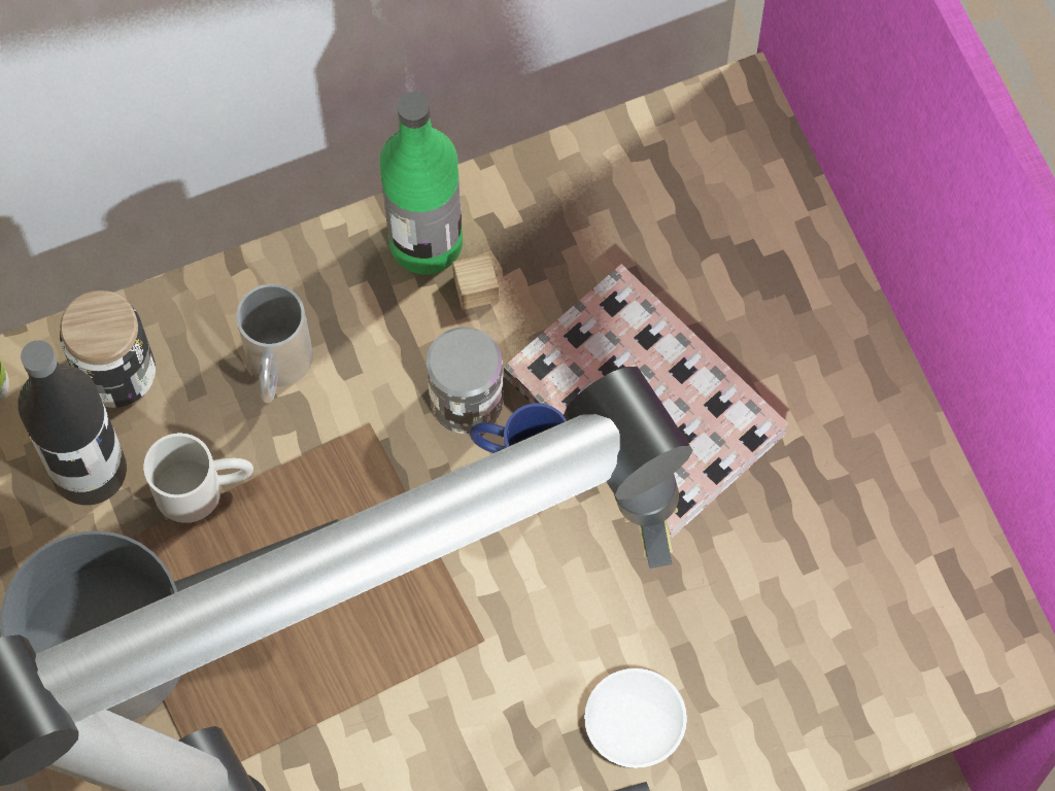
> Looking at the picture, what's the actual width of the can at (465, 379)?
0.07 m
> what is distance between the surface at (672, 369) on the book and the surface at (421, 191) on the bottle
0.32 m
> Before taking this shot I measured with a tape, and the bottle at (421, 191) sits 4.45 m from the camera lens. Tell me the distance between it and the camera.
4.45 m
